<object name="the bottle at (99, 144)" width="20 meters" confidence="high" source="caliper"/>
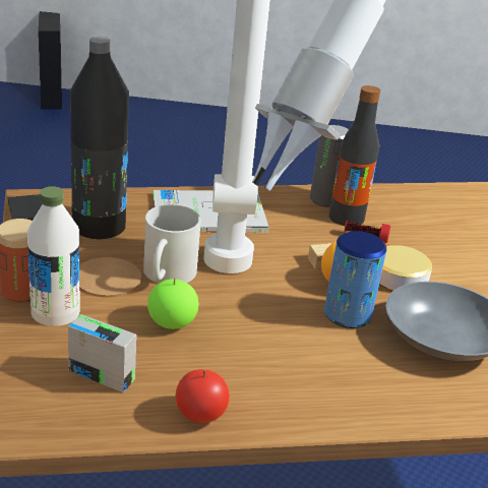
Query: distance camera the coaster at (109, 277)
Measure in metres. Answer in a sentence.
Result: It's 1.21 meters away.
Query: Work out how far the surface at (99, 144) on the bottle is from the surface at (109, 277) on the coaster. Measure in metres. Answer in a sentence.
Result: My estimate is 0.2 meters.
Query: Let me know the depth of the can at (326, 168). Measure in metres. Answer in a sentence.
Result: Its depth is about 1.39 meters.
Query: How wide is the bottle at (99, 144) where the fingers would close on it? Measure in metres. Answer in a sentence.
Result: About 0.08 meters, going by the photo. Is 20 meters a typo?
